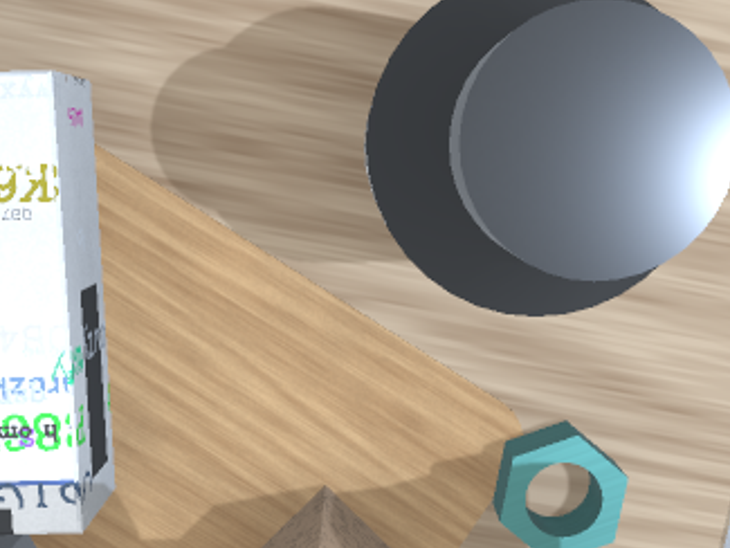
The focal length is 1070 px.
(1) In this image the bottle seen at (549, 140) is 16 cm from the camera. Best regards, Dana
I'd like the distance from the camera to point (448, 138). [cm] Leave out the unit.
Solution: 18.3
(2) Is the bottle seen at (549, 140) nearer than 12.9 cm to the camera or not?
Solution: nope
